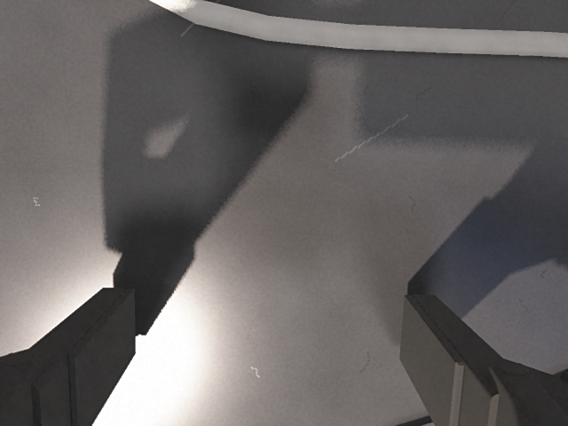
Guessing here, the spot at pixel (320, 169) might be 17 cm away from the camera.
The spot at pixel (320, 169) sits 13 cm from the camera.
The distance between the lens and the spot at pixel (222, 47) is 13 cm.
